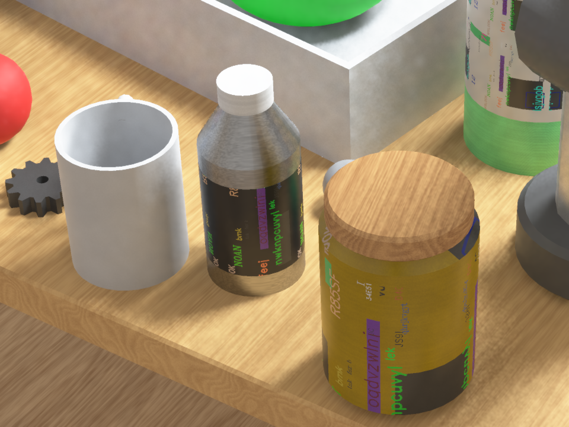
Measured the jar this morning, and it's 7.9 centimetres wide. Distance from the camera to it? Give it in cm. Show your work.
True span = 7.9 cm (as stated)
Endpoints: (320, 282), (478, 282)
Apparent span = 478 - 320 = 158 px
Focal length ≈ 1710 px
Depth = focal length · true span / apparent span = 1710 · 7.9 / 158 = 85.5 cm
